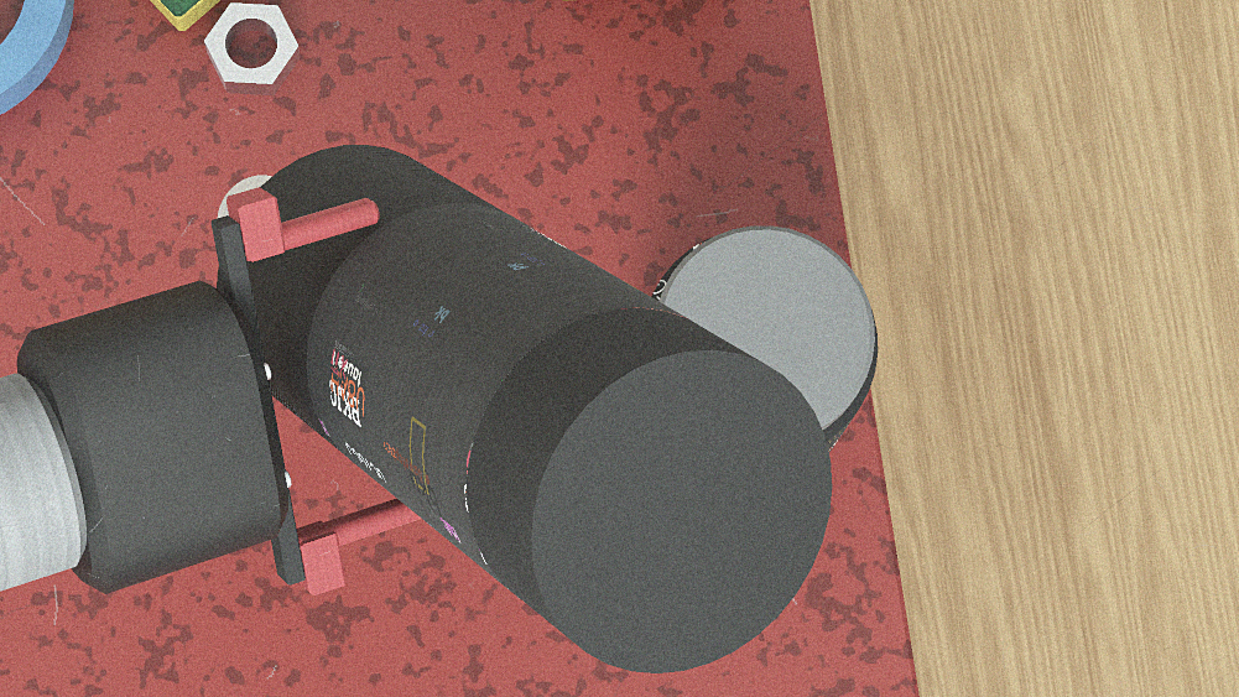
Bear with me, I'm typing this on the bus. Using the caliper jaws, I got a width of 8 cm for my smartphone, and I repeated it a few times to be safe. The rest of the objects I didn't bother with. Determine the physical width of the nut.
about 3.3 cm

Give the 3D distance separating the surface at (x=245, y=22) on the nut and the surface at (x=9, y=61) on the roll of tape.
about 9.3 cm

